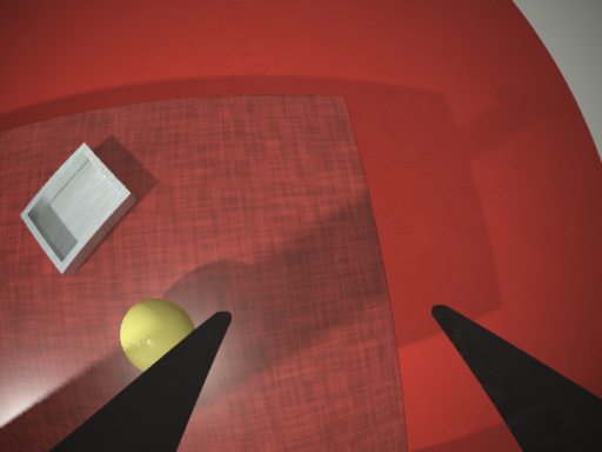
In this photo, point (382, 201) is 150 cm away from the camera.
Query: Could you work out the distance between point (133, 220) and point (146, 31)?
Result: Around 183.8 cm.
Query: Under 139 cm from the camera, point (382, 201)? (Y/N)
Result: N.
